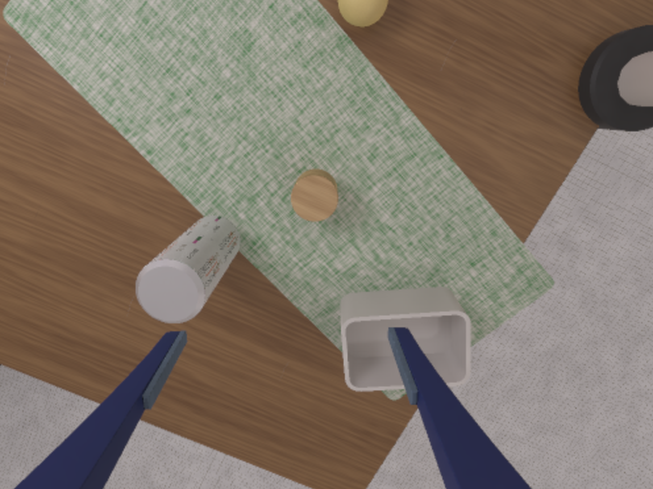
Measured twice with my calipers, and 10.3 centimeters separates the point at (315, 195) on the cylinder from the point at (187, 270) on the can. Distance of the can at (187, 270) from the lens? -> 23.2 centimeters.
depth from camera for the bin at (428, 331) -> 35.5 centimeters.
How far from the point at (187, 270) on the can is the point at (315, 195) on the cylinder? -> 10.3 centimeters.
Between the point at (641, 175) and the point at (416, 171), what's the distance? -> 90.2 centimeters.
